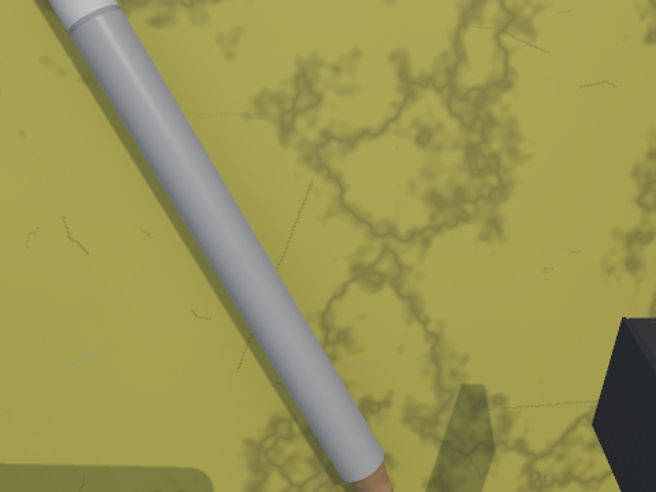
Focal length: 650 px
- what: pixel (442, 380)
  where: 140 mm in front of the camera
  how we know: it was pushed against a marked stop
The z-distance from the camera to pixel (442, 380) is 140 mm.
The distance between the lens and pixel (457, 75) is 132 mm.
